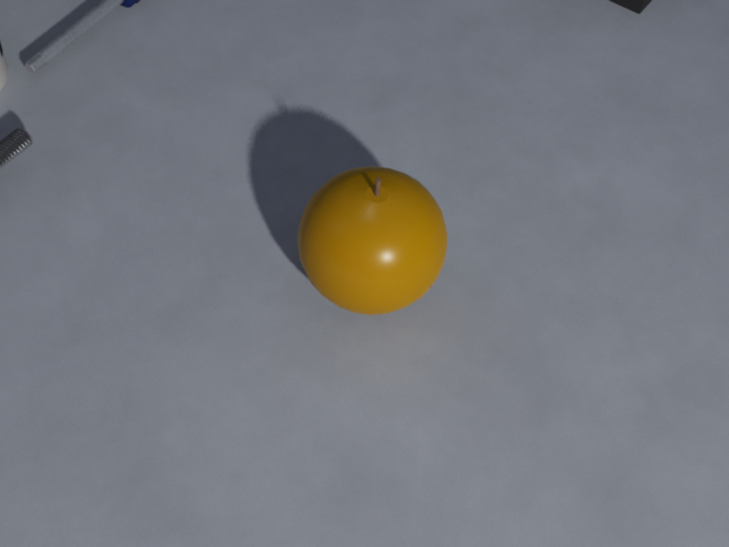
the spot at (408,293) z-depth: 18.8in
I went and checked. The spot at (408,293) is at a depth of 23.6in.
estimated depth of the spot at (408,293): 23.6in
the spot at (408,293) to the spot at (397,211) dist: 2in
